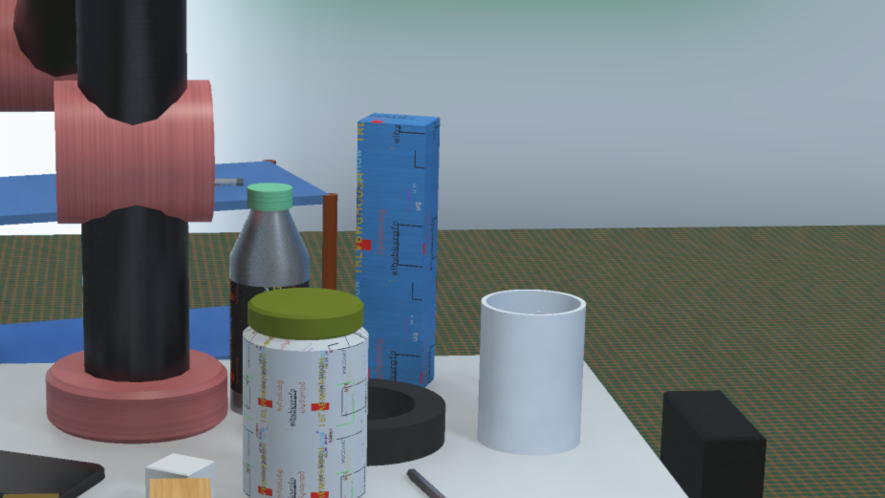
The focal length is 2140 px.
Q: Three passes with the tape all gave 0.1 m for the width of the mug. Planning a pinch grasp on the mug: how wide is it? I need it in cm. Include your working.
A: True size = 10.0 cm (your figure)
No estimate is needed, so the answer is 10.0 cm.
